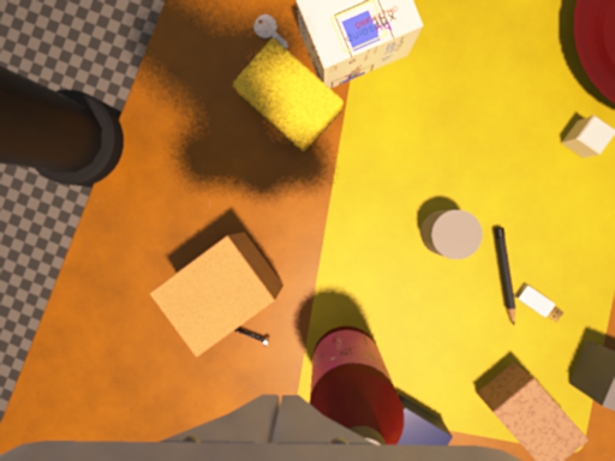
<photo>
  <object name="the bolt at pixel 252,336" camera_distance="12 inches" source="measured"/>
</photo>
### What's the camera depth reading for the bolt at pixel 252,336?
12 inches

